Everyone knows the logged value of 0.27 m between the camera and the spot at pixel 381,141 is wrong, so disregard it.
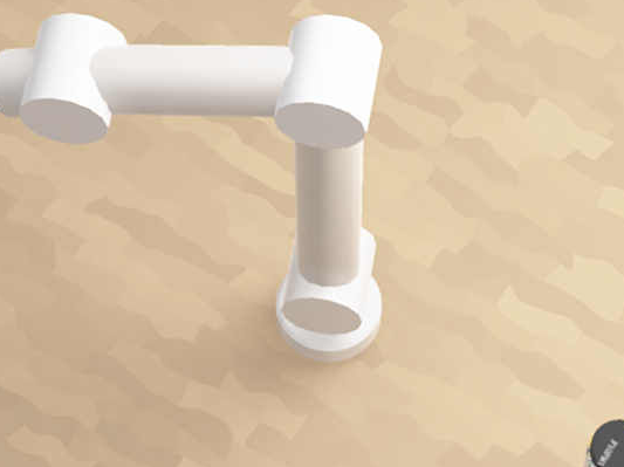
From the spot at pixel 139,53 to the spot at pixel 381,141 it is 0.56 m.
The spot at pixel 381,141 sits 3.14 m from the camera.
